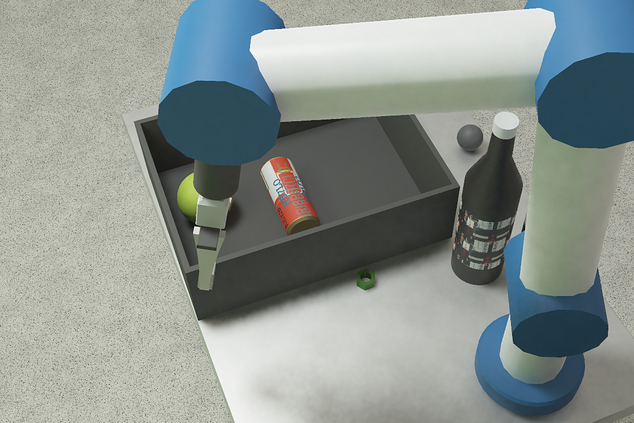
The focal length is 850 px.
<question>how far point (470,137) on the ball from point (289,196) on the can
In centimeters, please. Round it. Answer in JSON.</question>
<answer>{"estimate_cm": 32}</answer>
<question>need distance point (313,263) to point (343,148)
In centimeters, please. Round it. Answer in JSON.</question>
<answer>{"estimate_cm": 27}</answer>
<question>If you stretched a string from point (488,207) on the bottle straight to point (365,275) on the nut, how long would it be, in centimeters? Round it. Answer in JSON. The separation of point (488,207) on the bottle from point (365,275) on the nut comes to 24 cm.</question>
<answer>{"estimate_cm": 24}</answer>
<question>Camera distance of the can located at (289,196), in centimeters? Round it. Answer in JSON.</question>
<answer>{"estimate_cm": 131}</answer>
